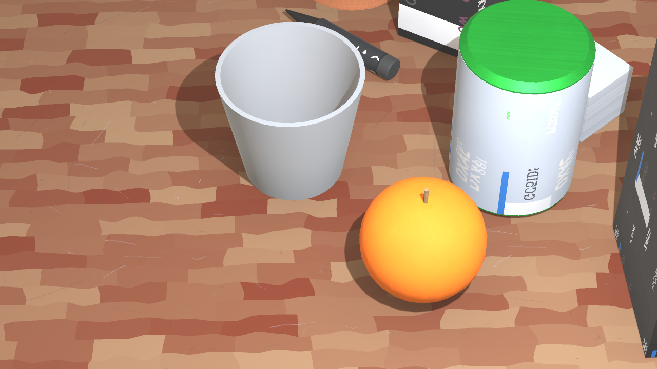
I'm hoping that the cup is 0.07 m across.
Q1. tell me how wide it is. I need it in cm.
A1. about 7.8 cm

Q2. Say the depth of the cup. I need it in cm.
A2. about 82.6 cm

